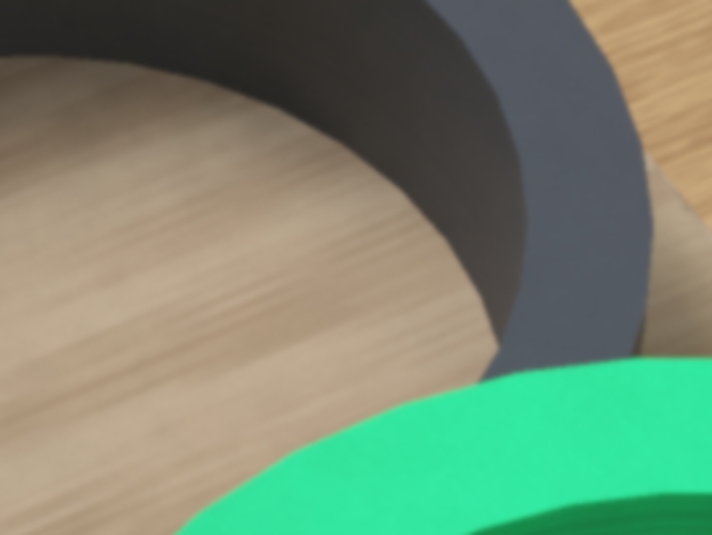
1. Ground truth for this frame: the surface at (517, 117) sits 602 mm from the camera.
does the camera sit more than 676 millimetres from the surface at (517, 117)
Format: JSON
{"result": false}
